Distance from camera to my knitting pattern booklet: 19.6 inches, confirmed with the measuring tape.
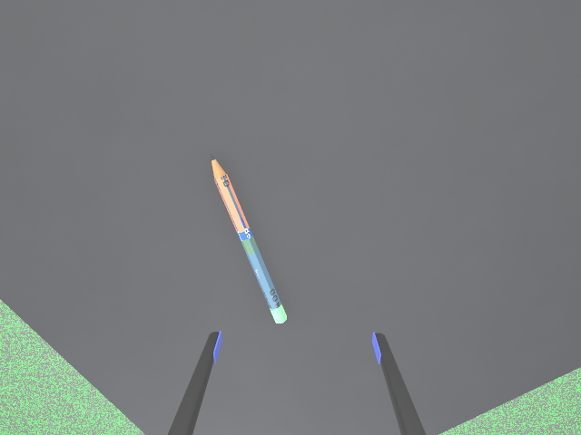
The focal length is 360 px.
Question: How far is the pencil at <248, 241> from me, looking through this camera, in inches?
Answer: Around 10.2 inches

